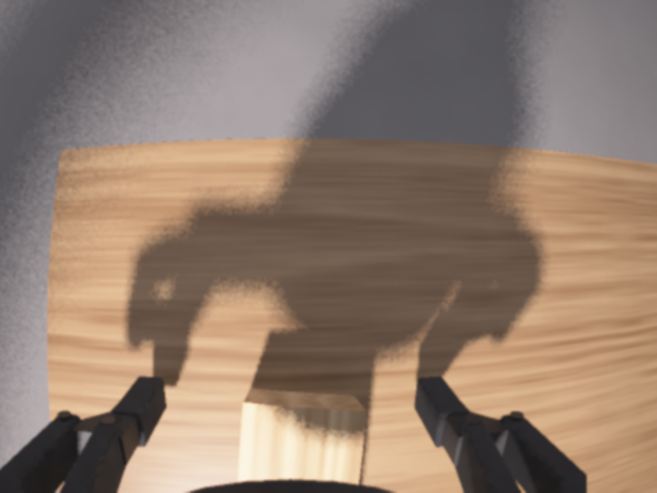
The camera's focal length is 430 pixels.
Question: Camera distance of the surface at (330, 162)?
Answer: 17.1 centimetres

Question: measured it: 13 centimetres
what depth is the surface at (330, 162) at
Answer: 13 centimetres

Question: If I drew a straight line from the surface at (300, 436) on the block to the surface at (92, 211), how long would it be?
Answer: 9.2 centimetres

